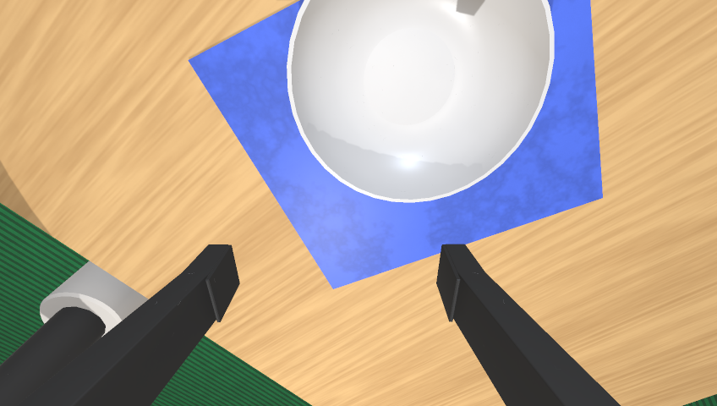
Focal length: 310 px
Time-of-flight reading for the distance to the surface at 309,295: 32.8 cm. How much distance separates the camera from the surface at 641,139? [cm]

25.1

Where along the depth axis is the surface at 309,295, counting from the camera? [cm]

32.8

